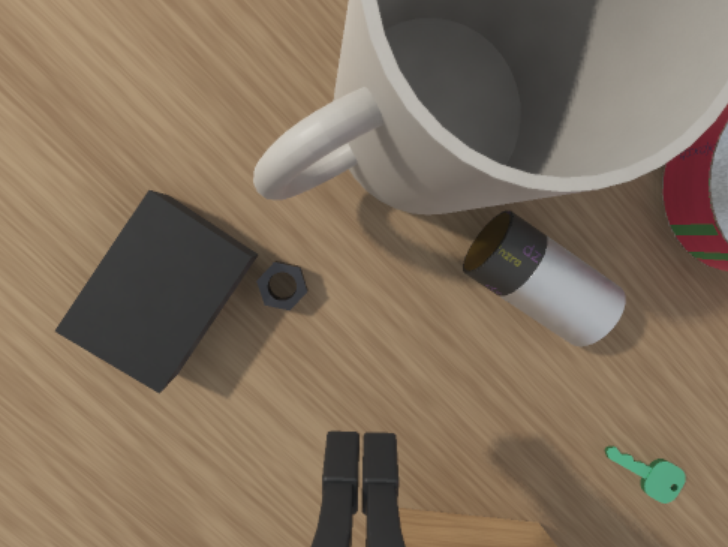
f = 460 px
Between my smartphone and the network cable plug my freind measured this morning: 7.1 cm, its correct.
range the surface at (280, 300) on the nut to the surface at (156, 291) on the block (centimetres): 5
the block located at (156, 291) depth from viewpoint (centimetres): 17.7
